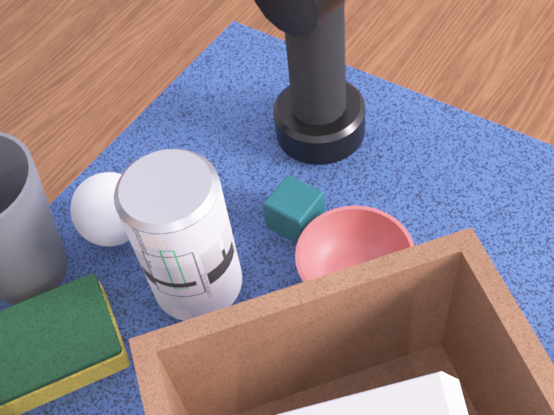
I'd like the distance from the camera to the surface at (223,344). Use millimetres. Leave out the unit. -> 404
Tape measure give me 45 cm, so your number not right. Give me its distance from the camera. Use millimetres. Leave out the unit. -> 450
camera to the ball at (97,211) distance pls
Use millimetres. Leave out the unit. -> 595
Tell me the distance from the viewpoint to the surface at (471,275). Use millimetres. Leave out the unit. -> 450
